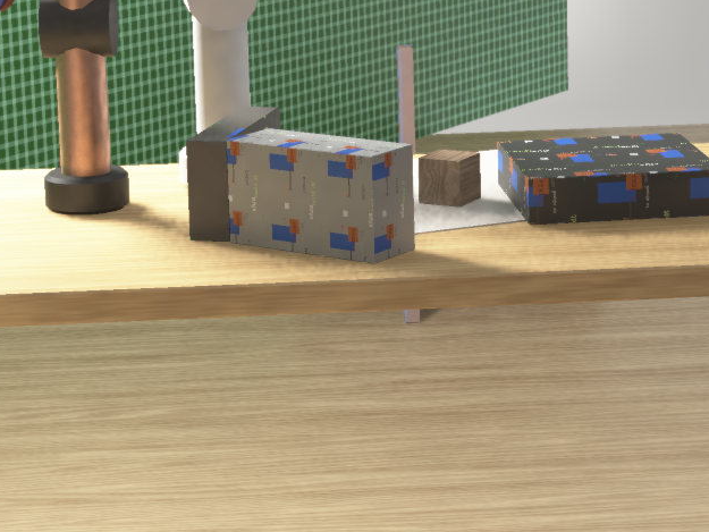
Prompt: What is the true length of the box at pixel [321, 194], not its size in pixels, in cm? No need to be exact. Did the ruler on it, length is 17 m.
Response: That 17 m doesn't fit this picture. I'd estimate 17cm.

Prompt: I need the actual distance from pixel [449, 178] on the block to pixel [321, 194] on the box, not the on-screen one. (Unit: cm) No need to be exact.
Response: 22cm.

